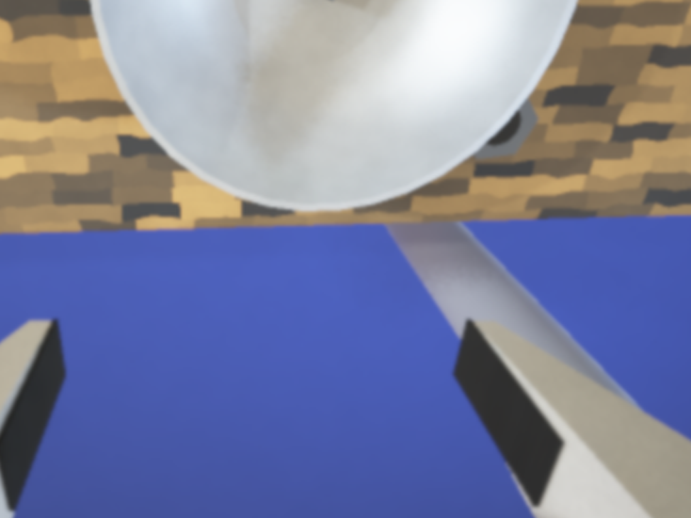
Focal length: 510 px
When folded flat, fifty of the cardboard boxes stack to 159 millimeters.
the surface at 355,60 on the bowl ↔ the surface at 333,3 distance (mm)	28
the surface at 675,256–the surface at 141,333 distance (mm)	1429
